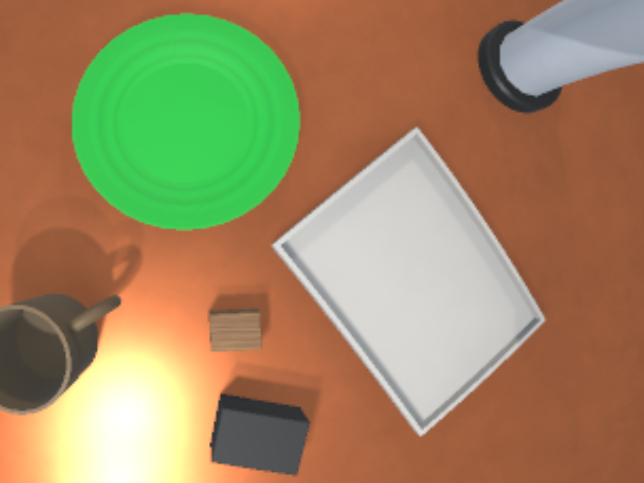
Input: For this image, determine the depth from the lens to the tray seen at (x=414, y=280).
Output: About 0.473m
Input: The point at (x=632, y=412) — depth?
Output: About 0.536m
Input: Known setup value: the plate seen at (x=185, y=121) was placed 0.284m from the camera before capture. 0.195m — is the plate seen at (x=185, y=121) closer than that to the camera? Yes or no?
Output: No
